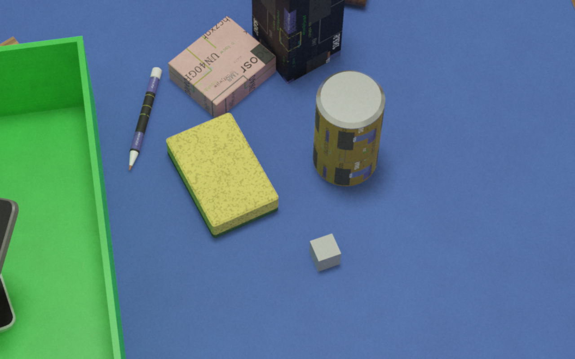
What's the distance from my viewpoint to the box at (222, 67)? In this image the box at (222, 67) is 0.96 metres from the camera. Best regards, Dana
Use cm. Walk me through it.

Distance from the camera ≈ 96.0 cm (from the question)
No estimate is needed, so the answer is 96.0 cm.
